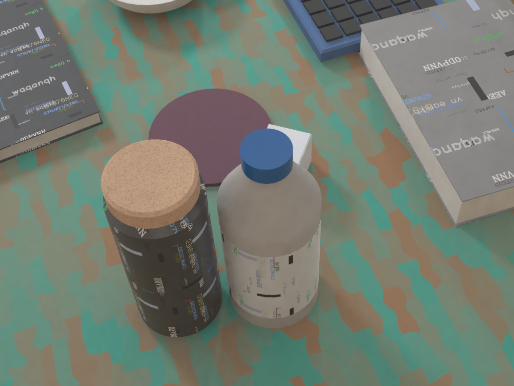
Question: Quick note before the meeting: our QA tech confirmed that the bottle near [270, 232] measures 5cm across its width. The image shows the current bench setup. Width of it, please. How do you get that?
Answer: True size = 5.0 cm (your figure)
So the width is 5.0 cm.
